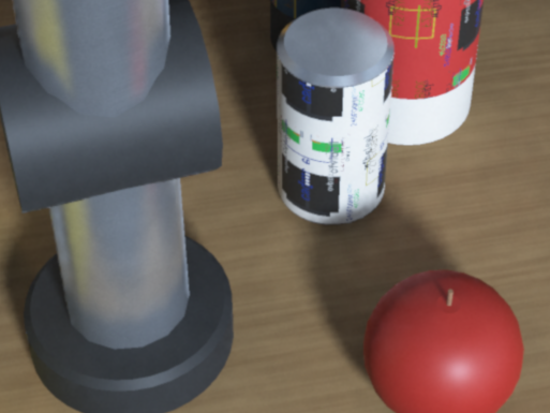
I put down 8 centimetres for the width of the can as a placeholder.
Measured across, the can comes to 6 centimetres.
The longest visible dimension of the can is 13 centimetres.
